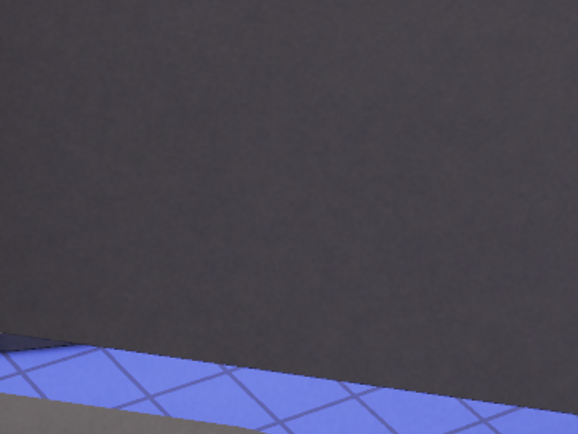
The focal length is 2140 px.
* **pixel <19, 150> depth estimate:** 13.7 inches
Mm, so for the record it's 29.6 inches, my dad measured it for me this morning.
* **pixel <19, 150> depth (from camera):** 29.6 inches
